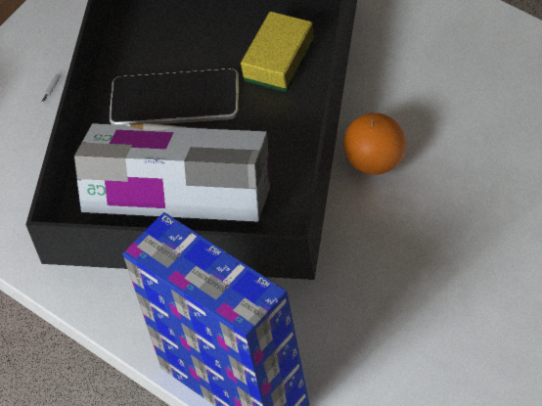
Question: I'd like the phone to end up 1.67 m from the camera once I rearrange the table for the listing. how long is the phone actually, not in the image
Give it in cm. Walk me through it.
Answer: Depth ≈ 192.6 cm
Endpoints: (110, 102), (238, 93)
Size in the image = √((238 − 110)² + (102 − 93)²) = 128 px
Focal length ≈ 1680 px
Physical size = depth × size in the image ÷ focal length = 192.6 × 128 ÷ 1680 = 14.7 cm
